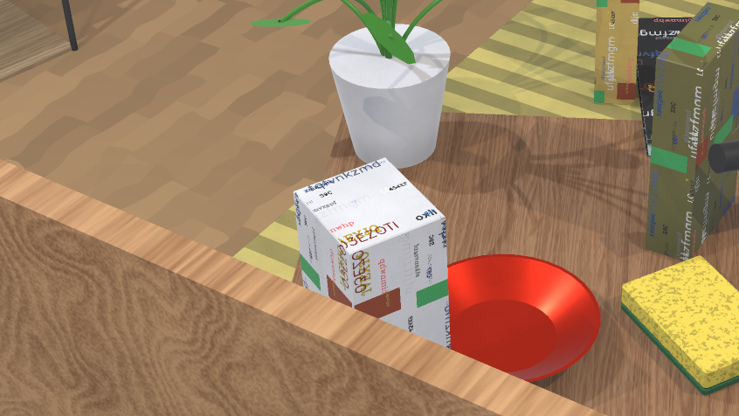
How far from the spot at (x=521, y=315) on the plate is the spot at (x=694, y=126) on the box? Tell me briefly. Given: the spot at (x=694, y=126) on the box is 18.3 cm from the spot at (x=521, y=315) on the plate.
It's 18.3 cm, as stated.

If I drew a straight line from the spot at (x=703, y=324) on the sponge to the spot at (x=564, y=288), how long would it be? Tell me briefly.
It comes to 10.7 cm.

